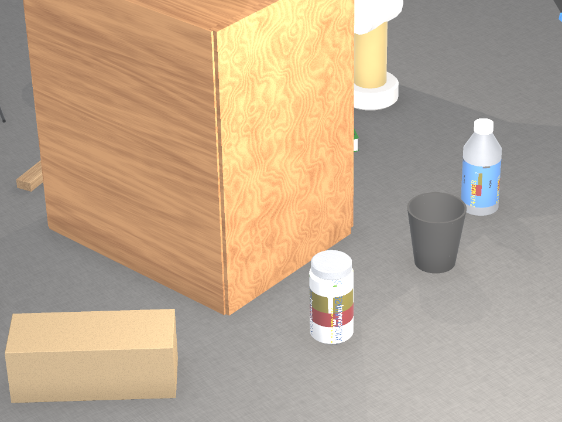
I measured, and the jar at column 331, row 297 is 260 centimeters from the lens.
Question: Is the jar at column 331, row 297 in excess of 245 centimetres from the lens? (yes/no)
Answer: yes

